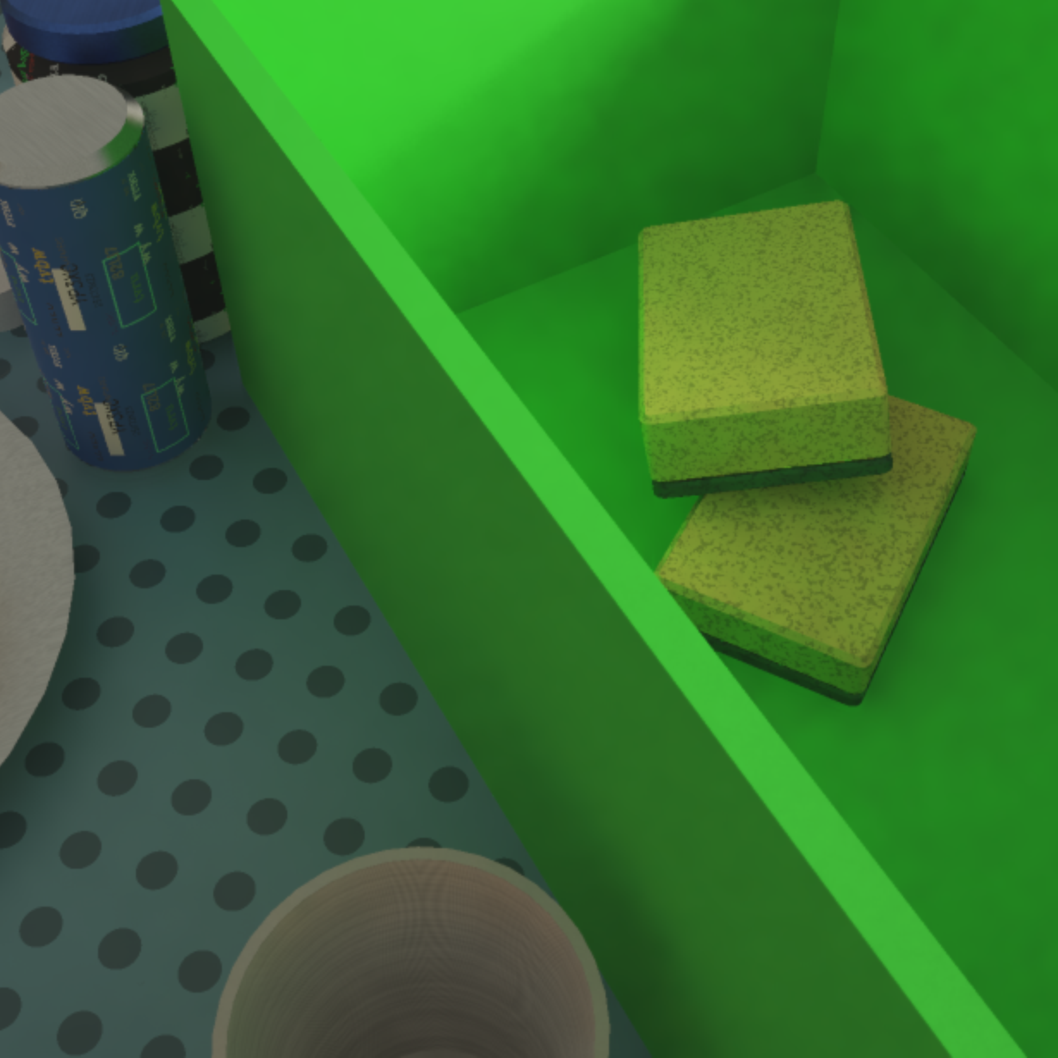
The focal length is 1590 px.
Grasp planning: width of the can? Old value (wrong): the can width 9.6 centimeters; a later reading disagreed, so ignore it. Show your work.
Distance from the camera ~ 50.0 cm
Endpoints: (15, 300), (174, 245)
Apparent span = sqrt((174 - 15)**2 + (300 - 245)**2) = 168 px
True span = distance from the camera * apparent span / focal length = 50.0 * 168 / 1590 = 5.3 cm
